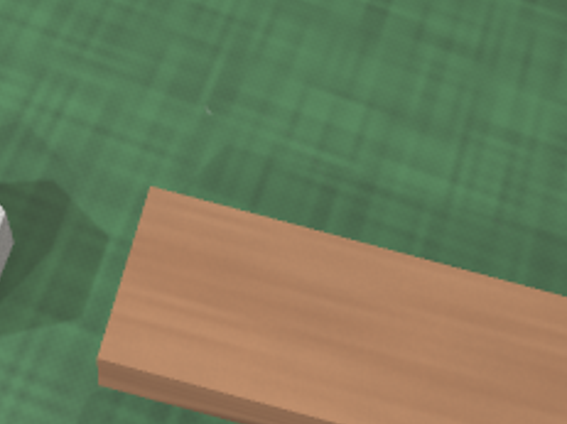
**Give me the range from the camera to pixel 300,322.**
17.3 cm

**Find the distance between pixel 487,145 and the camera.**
22.2 cm

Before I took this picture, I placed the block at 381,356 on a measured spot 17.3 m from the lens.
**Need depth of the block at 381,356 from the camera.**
That 17.3 m doesn't fit this picture. I'd estimate 17.3 cm.

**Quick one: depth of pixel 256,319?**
17.1 cm

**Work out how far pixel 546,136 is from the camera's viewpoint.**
22.6 cm

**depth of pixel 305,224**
20.5 cm

